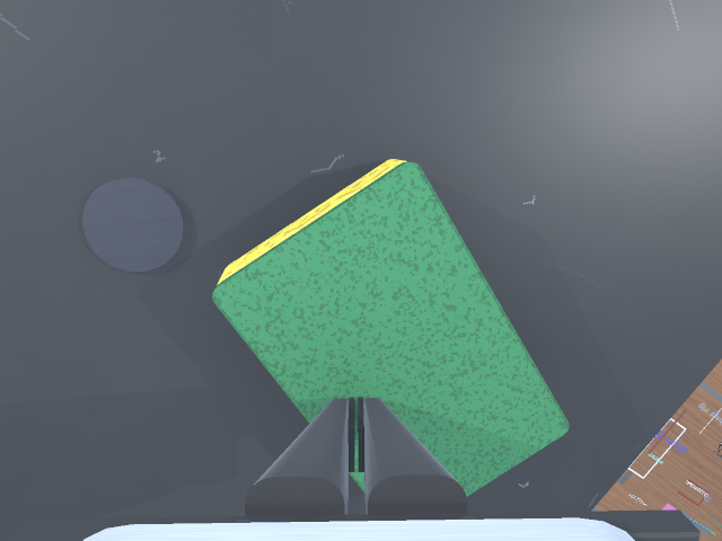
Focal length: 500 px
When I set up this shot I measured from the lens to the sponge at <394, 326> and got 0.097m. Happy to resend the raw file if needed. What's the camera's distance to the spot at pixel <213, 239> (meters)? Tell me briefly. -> 0.107m.
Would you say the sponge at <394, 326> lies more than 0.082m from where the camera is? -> yes
